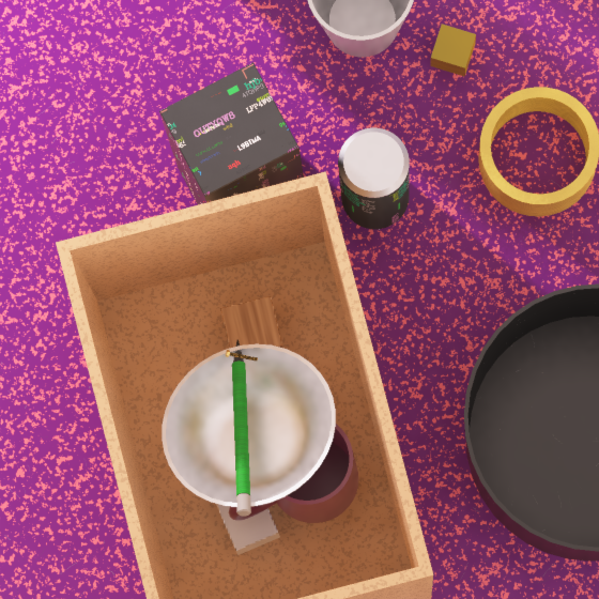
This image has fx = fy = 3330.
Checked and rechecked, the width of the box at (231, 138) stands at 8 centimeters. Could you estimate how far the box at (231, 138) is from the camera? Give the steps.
Actual span ≈ 8.0 cm (from the question)
Opposite edges: (180, 170), (282, 117)
Apparent span = √((282 − 180)² + (170 − 117)²) = 115 px
Distance from the camera = focal length × actual span ÷ apparent span = 3330 × 8.0 ÷ 115 = 231.7 cm
